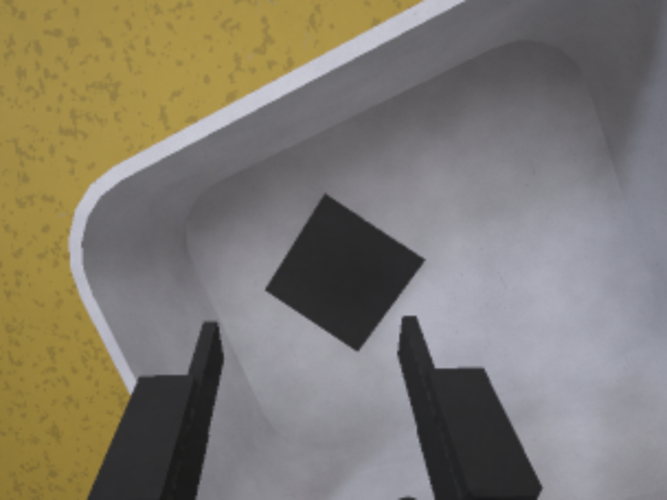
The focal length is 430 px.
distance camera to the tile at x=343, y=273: 230 millimetres
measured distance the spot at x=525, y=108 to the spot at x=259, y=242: 145 millimetres
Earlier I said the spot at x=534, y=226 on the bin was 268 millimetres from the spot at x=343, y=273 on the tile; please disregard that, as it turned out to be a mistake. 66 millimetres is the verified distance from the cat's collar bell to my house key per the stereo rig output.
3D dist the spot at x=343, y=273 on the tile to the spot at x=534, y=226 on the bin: 96 millimetres
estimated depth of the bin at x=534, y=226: 219 millimetres
